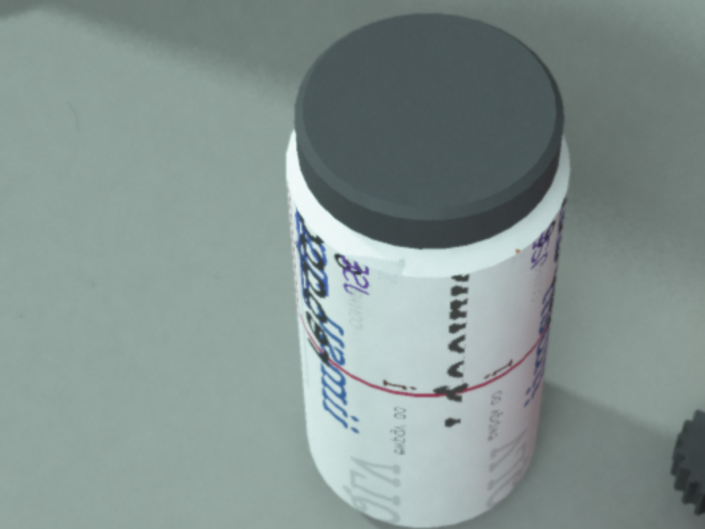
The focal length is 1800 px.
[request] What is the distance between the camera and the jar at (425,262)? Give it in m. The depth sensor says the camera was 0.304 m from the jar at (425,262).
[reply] 0.304
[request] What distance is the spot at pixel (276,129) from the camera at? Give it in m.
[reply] 0.449
